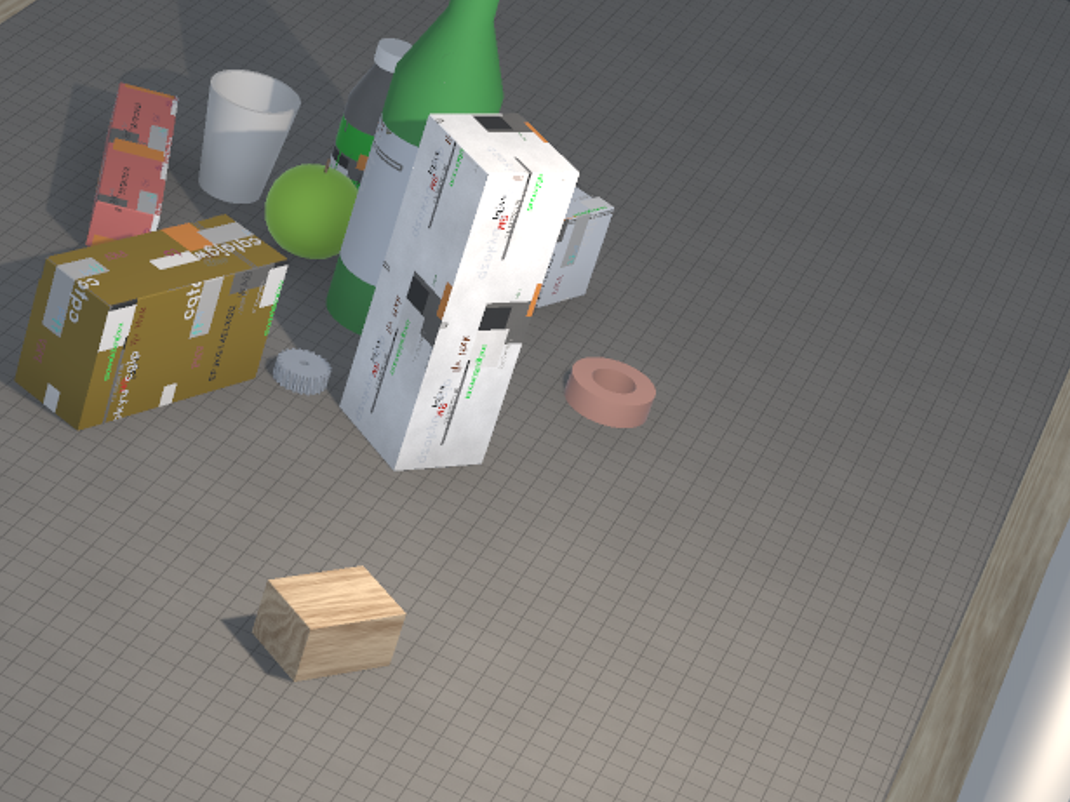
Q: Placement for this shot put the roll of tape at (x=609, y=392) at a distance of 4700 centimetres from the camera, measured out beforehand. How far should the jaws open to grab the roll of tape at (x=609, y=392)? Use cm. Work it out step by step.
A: 4700 centimetres can't be right, so I'll go by the picture.
Distance ≈ 223.1 cm
Edge pixels: (570, 378), (650, 407)
Size in pixels = √((650 − 570)² + (407 − 378)²) = 85 px
Focal length ≈ 3230 px
Actual size = distance × size in pixels ÷ focal length = 223.1 × 85 ÷ 3230 = 5.9 cm
